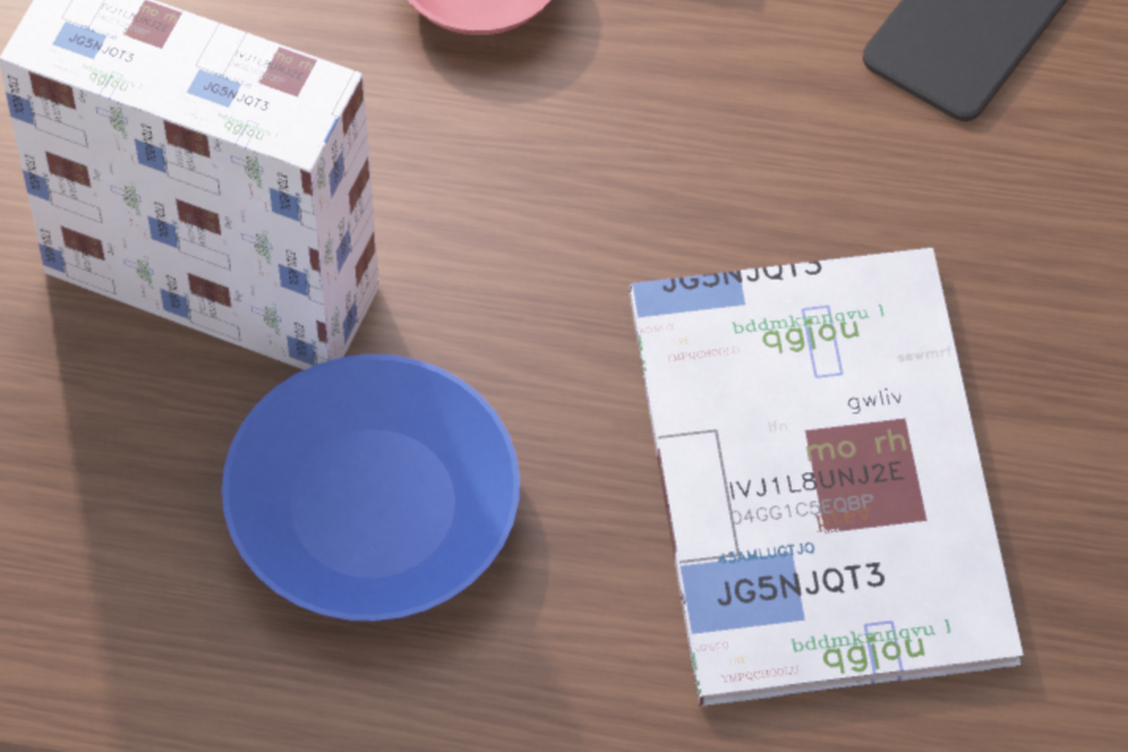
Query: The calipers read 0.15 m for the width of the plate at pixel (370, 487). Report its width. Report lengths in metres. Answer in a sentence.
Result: The width across the plate at pixel (370, 487) works out to 0.15 m.
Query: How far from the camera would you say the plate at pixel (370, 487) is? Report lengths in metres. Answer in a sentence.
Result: The distance from the camera to the plate at pixel (370, 487) is 1.99 m.
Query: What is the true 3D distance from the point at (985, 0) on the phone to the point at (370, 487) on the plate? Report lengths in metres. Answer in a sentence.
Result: The direct distance between the point at (985, 0) on the phone and the point at (370, 487) on the plate works out to 0.45 m.
